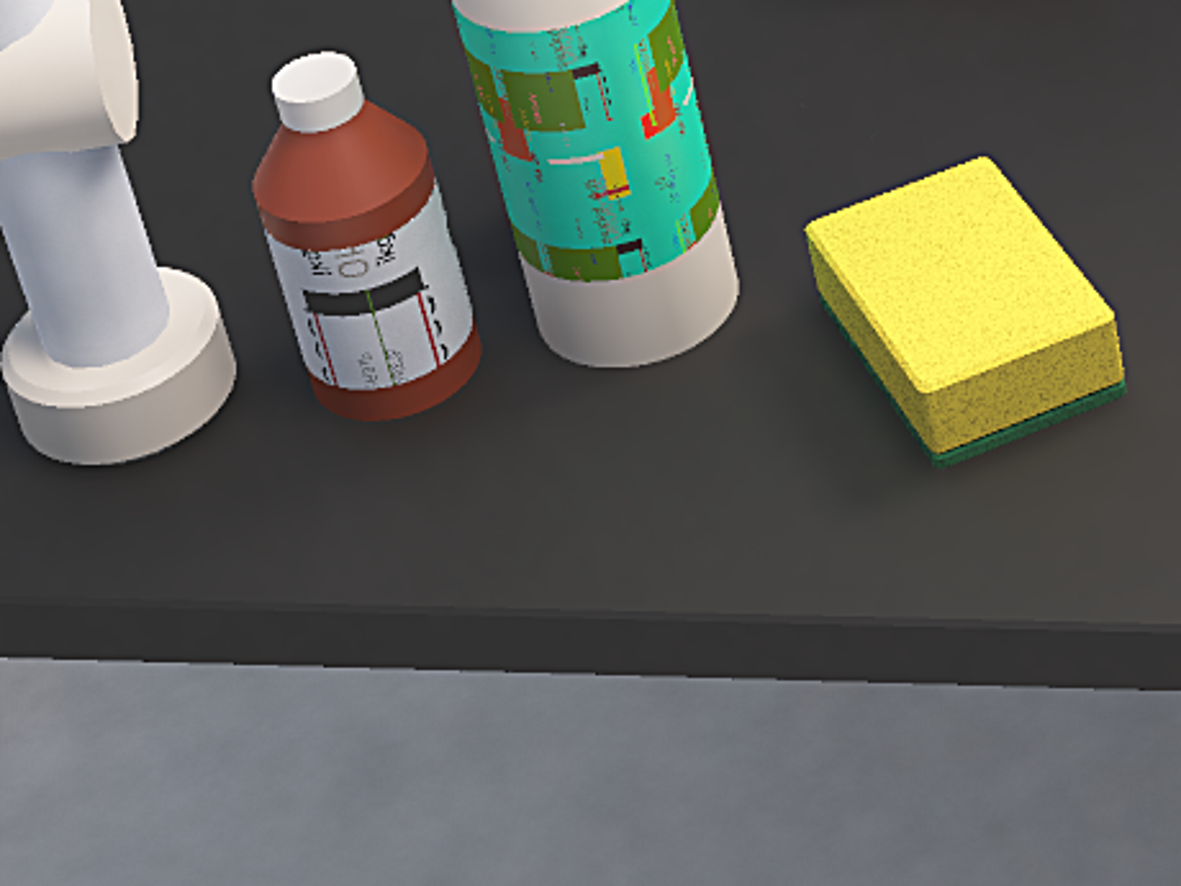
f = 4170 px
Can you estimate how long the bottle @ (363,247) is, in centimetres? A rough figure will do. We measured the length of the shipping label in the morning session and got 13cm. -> around 14cm
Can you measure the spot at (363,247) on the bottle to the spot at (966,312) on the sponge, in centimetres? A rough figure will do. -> around 22cm
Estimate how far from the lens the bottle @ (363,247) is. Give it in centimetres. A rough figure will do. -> around 148cm
